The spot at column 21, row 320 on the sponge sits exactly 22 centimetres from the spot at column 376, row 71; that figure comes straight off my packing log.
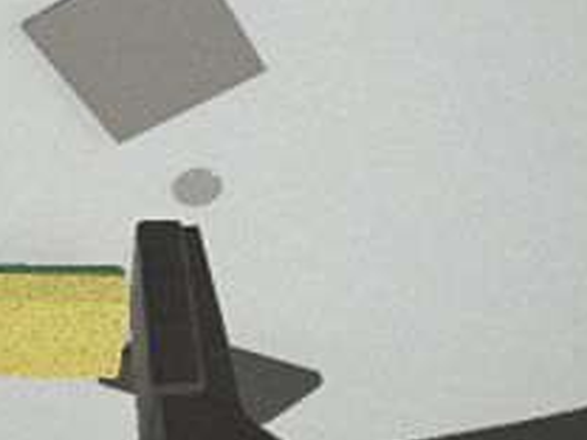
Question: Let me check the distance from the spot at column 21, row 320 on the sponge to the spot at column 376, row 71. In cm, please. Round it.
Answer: 22 centimetres.

